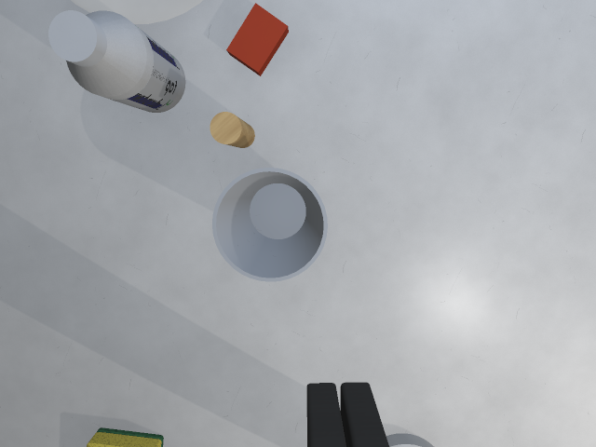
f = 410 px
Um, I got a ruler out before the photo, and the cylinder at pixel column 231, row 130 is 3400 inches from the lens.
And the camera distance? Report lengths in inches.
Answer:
It looks closer to 12.3 inches, so I'd double-check that 3400 inches.
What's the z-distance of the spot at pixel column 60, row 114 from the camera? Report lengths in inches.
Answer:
15.5 inches
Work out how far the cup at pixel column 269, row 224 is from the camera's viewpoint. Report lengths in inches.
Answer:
15.8 inches
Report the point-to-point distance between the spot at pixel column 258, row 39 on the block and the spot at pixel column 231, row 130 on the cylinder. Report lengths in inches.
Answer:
4.3 inches
